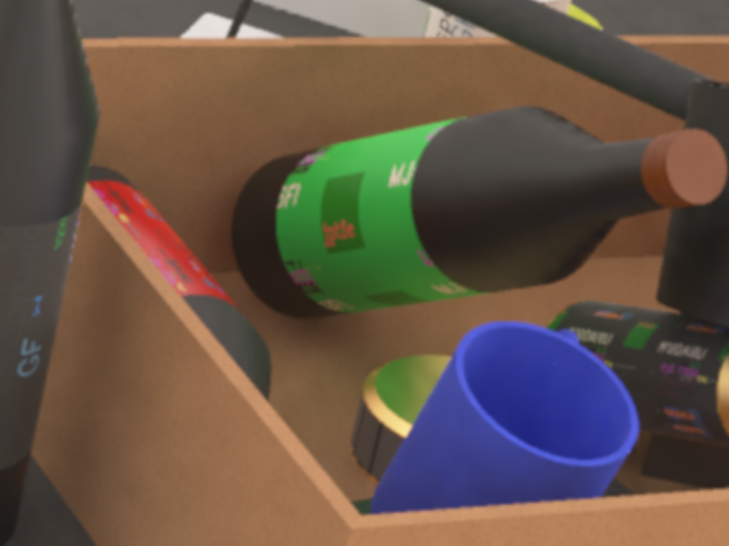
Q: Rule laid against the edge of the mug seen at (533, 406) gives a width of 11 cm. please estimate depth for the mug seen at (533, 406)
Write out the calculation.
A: Actual size = 11.0 cm (as stated)
Edges: (415, 420), (633, 404)
Apparent size = √((633 − 415)² + (420 − 404)²) = 219 px
Focal length ≈ 4050 px
Depth = focal length × actual size ÷ apparent size = 4050 × 11.0 ÷ 219 = 203.4 cm
